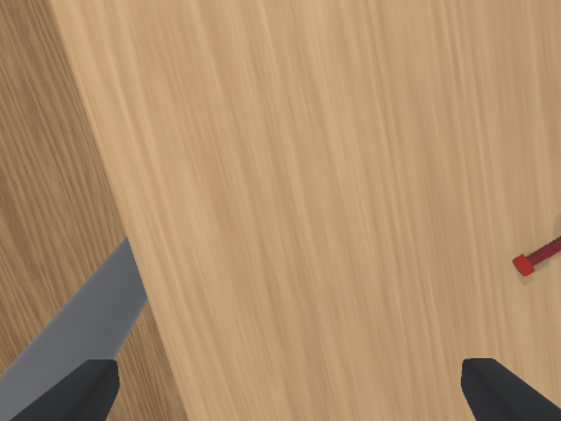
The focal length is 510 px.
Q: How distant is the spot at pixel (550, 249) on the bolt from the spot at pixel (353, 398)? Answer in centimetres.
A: 12 centimetres.
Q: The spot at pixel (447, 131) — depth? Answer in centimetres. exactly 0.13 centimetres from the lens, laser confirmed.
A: About 22.6 centimetres, going by the photo. Is 0.13 centimetres a typo?
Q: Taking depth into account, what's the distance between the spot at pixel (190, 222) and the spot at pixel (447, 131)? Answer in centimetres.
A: 12.3 centimetres.
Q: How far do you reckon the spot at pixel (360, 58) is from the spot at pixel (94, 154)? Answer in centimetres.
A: 106.6 centimetres.
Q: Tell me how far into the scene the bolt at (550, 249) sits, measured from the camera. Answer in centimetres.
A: 23.4 centimetres.
